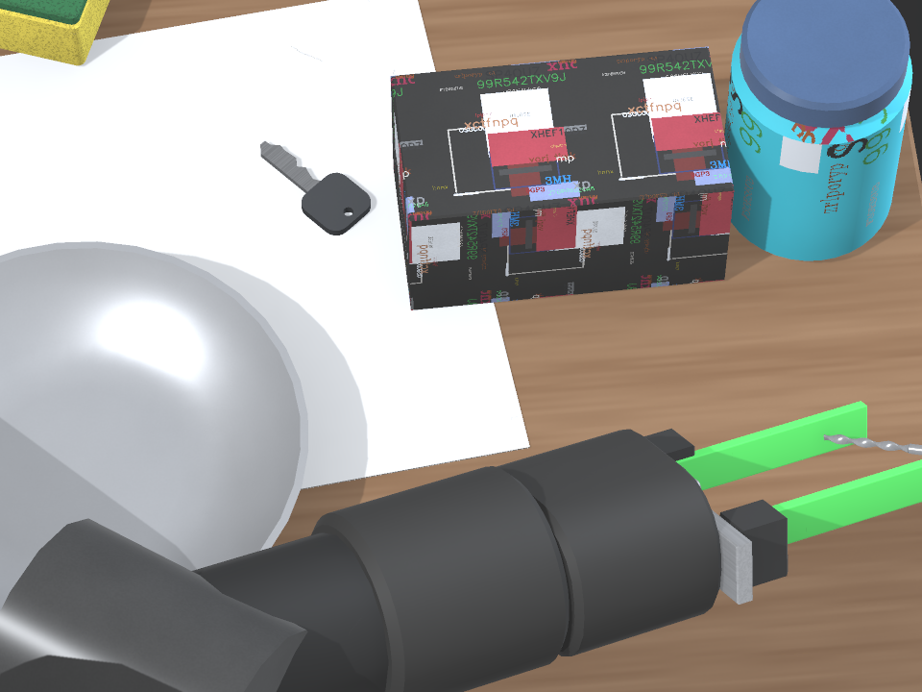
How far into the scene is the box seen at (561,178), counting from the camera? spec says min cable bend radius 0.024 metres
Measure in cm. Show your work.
True span ~ 12.5 cm
Opposite edges: (396, 193), (728, 161)
Apparent span = sqrt((728 - 396)**2 + (193 - 161)**2) = 334 px
Focal length ~ 3840 px
Depth = focal length * true span / apparent span = 3840 * 12.5 / 334 = 143.7 cm
